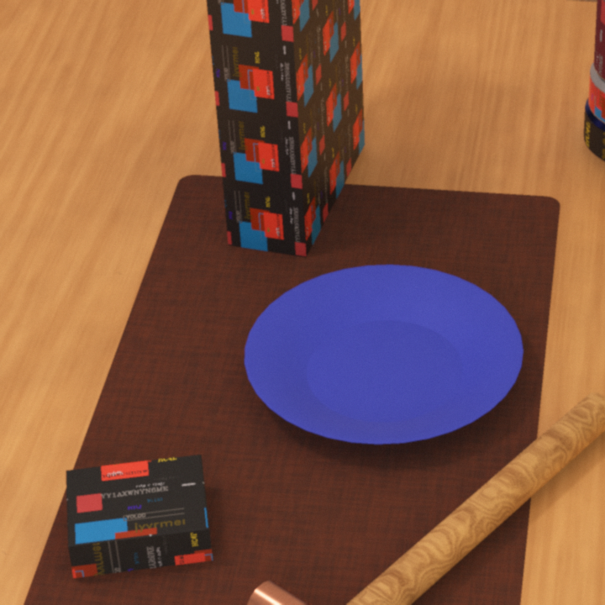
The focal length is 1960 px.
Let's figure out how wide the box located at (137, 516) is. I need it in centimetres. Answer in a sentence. The true width of the box located at (137, 516) is 8.3 cm.
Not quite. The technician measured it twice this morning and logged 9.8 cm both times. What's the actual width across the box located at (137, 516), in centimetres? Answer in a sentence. The true width of the box located at (137, 516) is 9.8 cm.
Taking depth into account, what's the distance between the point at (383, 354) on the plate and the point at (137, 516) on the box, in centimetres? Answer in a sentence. In the real scene, the point at (383, 354) on the plate and the point at (137, 516) on the box are separated by 27.2 cm, point to point.
